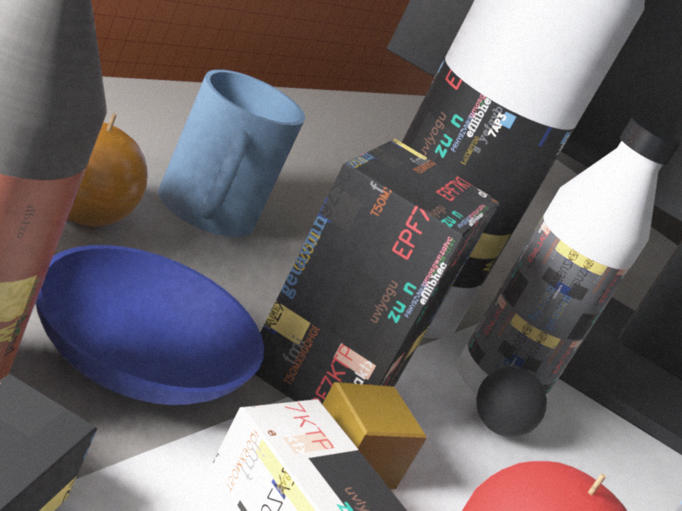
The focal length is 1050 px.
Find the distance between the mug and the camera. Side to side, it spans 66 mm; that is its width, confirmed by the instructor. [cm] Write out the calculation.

Real size = 6.6 cm, as given
Edge pixels: (181, 134), (278, 174)
Size in pixels = sqrt((278 - 181)**2 + (174 - 134)**2) = 105 px
Distance = focal length * real size / size in pixels = 1050 * 6.6 / 105 = 66.0 cm
